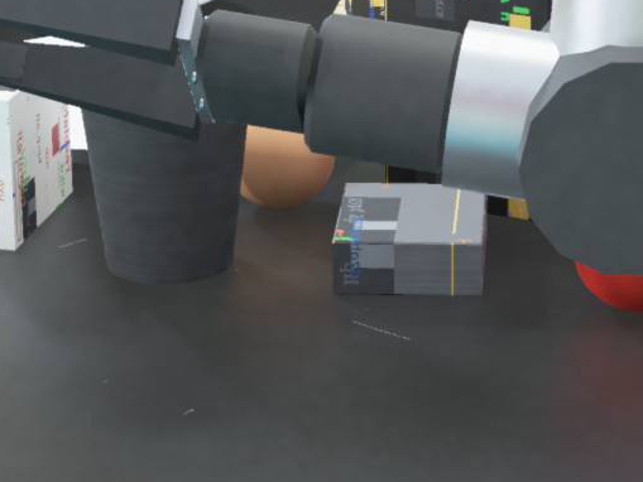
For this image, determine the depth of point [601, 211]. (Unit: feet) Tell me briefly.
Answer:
That's 3.9 ft.
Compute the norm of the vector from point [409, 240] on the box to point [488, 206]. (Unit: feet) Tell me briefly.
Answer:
Roughly 0.4 ft in a straight line.
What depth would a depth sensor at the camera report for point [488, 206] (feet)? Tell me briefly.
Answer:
Its depth is about 5 ft.
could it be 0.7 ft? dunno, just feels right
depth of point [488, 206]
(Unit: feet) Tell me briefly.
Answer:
I'd say 5 ft.
